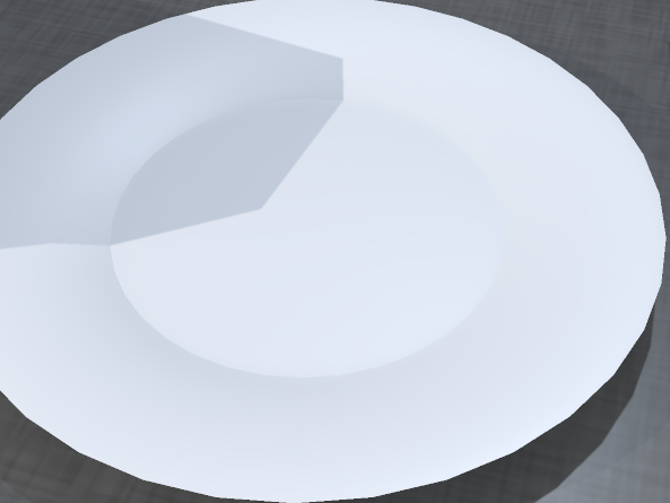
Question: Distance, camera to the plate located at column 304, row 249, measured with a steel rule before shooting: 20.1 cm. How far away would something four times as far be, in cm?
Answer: 80.4 centimeters

